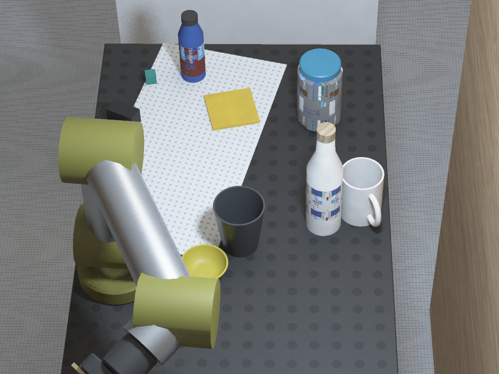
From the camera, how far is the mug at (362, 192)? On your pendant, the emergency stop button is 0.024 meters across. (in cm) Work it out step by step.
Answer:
True size: about 11.8 cm
Edge pixels: (360, 226), (364, 157)
Size in pixels = sqrt((364 - 360)^2 + (226 - 157)^2) = 69 px
Focal length: about 1380 px
Distance = focal length * true size / size in pixels = 1380 * 11.8 / 69 = 236.0 cm
